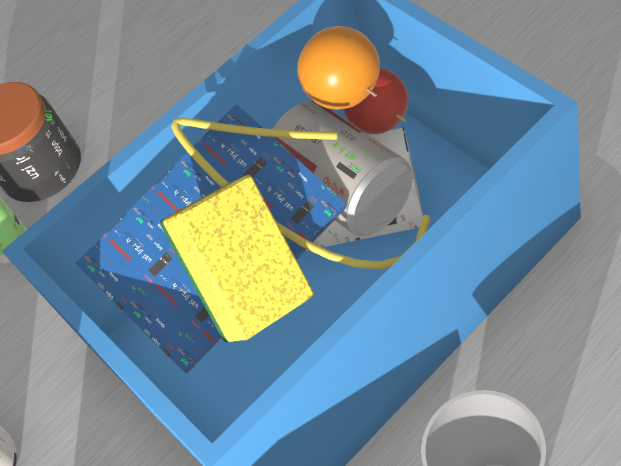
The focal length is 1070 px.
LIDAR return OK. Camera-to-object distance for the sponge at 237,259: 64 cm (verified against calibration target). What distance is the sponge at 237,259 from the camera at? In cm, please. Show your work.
Depth ≈ 64.0 cm, as given
So the depth is 64.0 cm.
